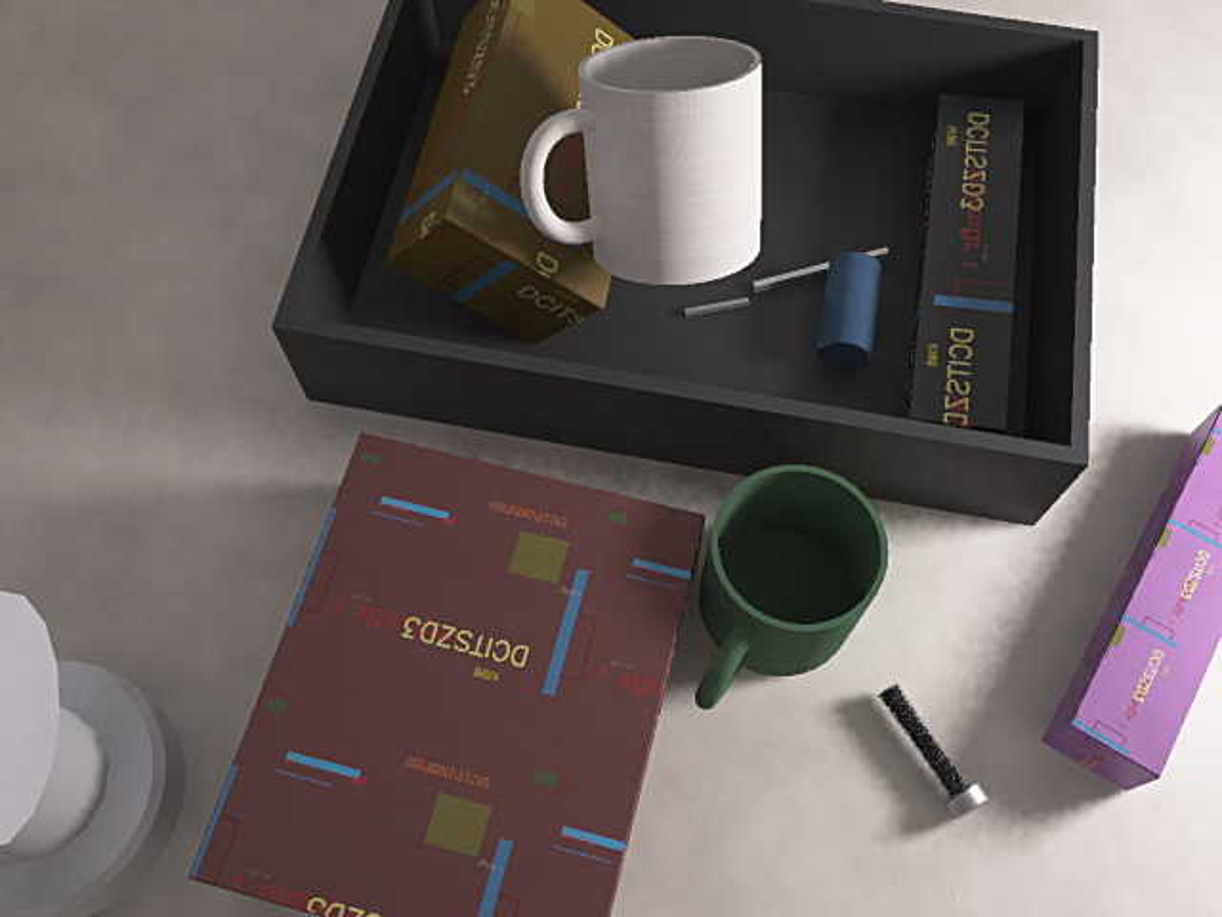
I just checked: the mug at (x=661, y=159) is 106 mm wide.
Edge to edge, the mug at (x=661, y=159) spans 106 mm.
